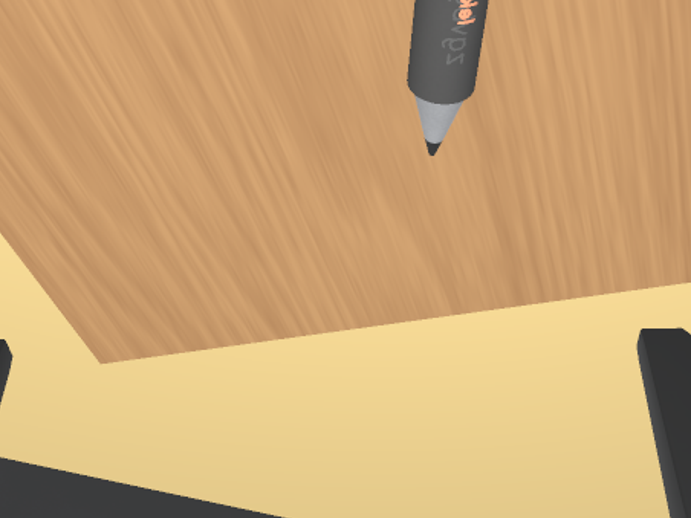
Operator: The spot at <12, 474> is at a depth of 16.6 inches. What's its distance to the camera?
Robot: 16.6 inches.
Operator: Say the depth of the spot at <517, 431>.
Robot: Approx. 11.9 inches.
